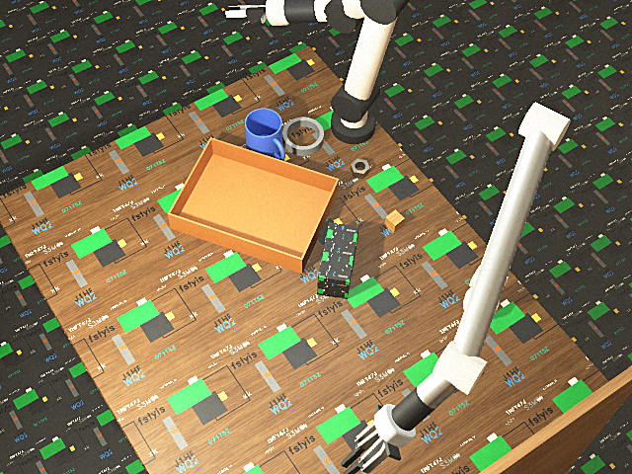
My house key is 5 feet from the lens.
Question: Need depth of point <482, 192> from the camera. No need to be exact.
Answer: 10 feet

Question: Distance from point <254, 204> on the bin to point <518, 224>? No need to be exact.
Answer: 3 feet

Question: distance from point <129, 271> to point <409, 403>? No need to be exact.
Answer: 3 feet

